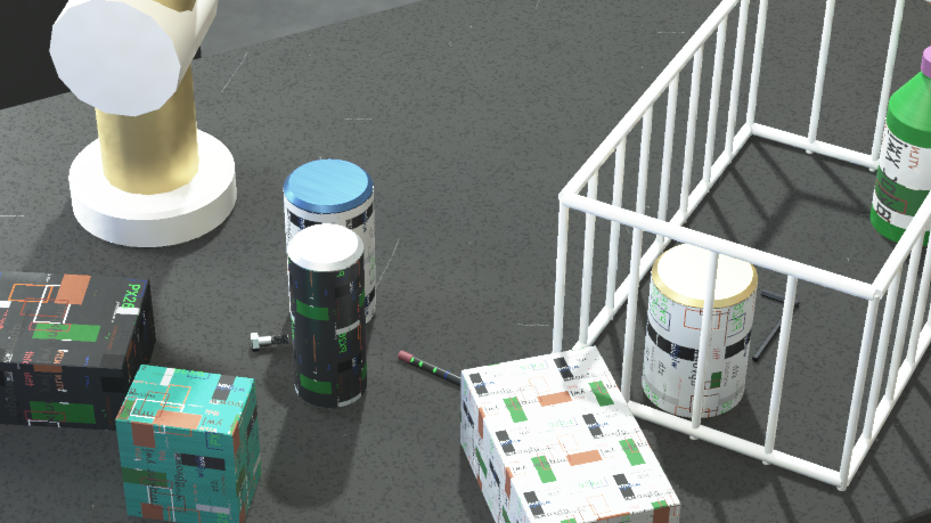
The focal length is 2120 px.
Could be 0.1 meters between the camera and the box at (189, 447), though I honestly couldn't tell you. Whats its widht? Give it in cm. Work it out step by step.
Depth ≈ 143.1 cm
Endpoints: (117, 438), (259, 456)
Span in pixels = √((259 − 117)² + (456 − 438)²) = 143 px
Physical span = depth × span in pixels ÷ focal length = 143.1 × 143 ÷ 2120 = 9.7 cm
